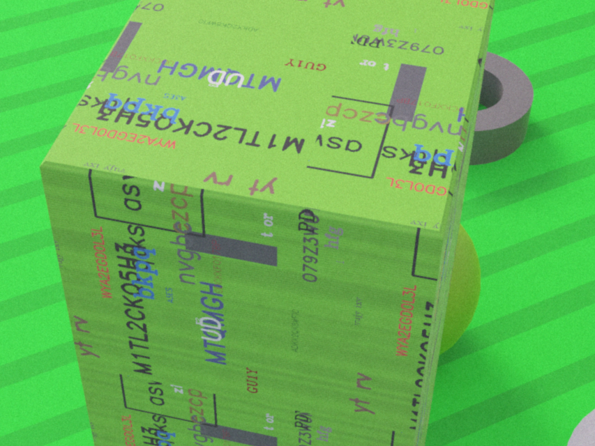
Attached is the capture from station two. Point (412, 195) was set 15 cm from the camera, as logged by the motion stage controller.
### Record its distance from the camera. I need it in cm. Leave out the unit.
15

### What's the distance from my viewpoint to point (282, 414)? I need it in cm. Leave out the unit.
18

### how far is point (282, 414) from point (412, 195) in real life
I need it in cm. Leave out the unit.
4.9

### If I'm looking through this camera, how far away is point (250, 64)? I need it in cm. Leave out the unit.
17

